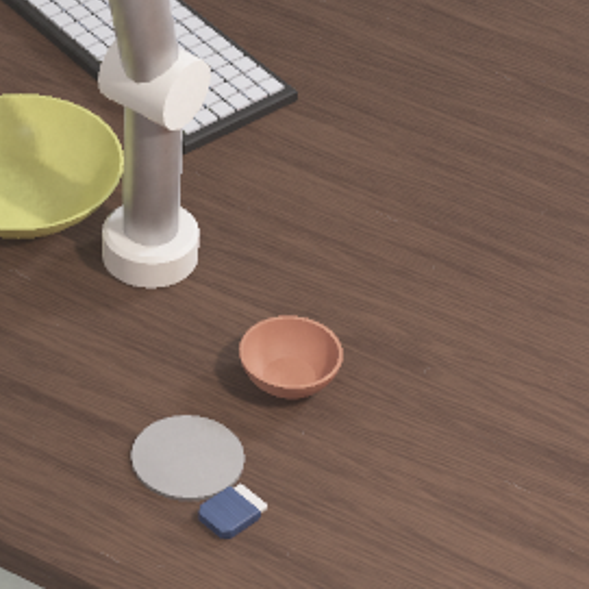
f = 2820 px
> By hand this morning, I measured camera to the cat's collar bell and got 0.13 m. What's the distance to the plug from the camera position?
Roughly 2.15 m
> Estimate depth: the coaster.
Roughly 2.21 m
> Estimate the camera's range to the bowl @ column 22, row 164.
Roughly 2.48 m
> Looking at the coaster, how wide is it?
Roughly 0.08 m
